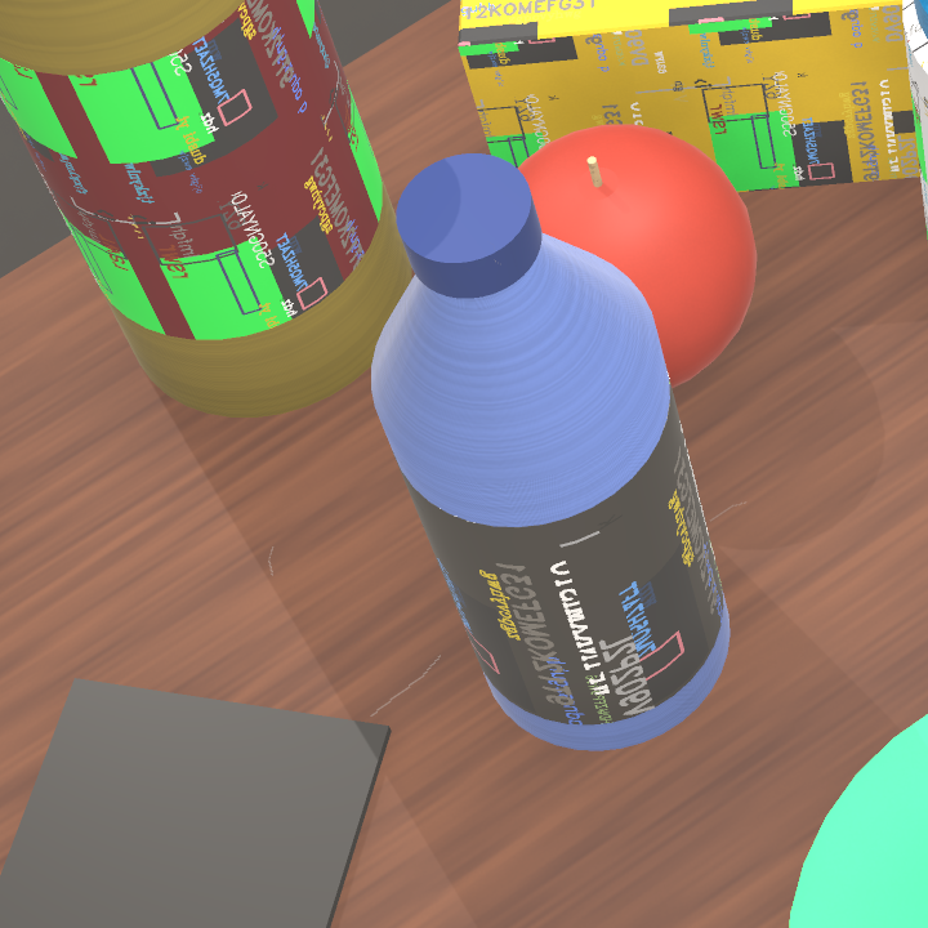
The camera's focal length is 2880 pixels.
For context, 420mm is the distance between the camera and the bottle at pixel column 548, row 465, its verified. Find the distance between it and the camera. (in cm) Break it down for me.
Distance from the camera = 42.0 cm, as given
There's nothing to calculate: the depth is 42.0 cm.
